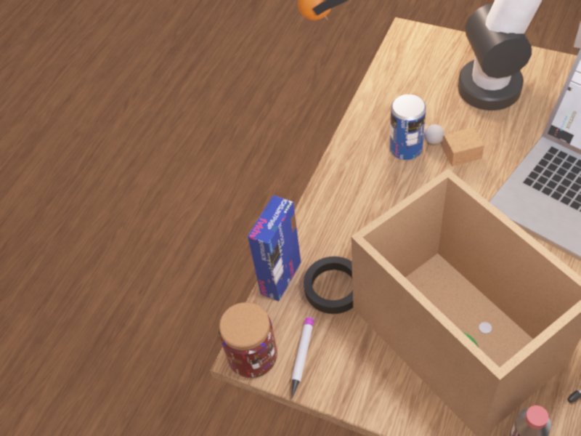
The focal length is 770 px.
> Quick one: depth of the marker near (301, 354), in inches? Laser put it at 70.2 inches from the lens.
70.2 inches
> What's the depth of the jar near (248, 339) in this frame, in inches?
about 65.5 inches
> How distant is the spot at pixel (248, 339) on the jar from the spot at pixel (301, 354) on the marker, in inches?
about 7 inches
